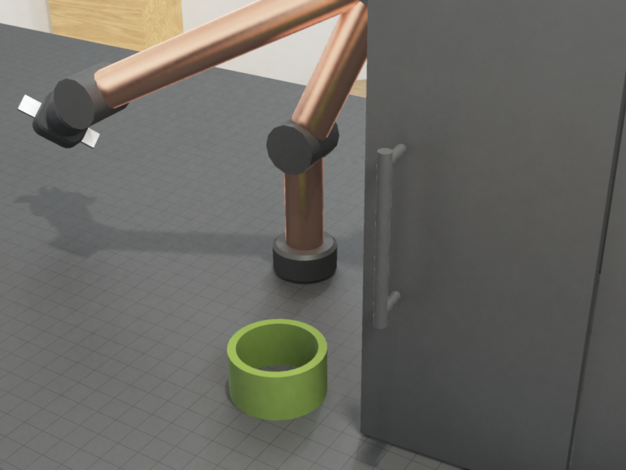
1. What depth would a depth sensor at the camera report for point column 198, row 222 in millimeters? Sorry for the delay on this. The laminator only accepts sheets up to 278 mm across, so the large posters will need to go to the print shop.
1208 mm.
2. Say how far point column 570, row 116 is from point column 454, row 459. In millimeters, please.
322 mm.
